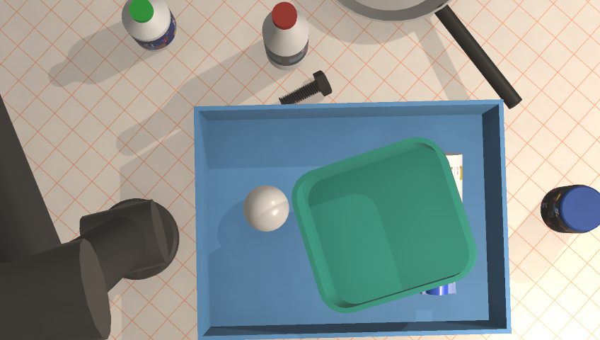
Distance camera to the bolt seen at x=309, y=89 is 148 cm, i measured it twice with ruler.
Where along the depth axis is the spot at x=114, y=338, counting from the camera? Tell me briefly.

It's 148.1 cm away.

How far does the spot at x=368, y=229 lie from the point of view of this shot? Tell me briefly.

137.8 cm from the camera.

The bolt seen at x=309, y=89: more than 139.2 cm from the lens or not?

Yes

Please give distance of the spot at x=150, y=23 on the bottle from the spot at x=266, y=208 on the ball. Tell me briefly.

31.4 cm

